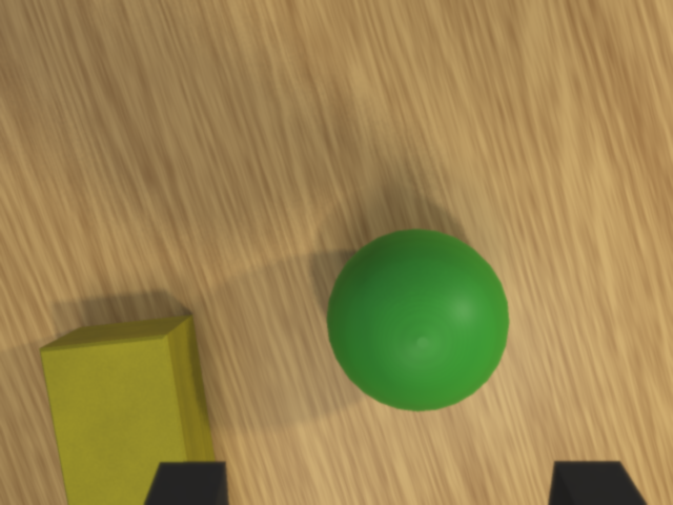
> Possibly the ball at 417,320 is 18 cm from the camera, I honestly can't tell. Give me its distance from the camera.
The z-distance from the camera to the ball at 417,320 is 20.6 cm.
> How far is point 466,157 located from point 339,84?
Taking depth into account, point 466,157 and point 339,84 are 6 cm apart.
